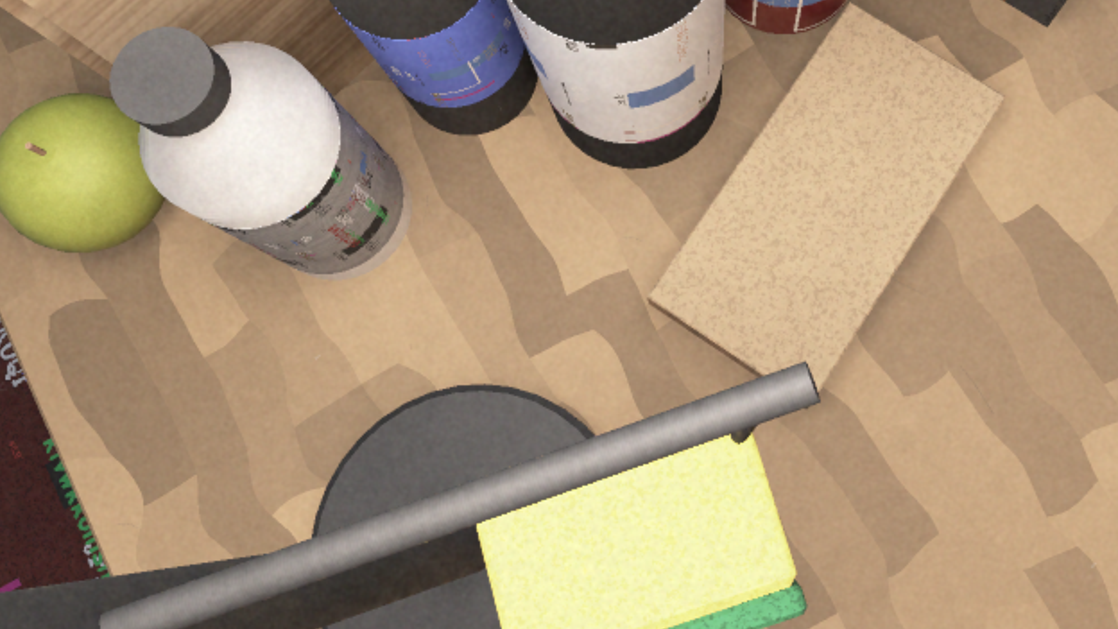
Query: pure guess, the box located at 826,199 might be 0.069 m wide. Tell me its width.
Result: ~0.077 m
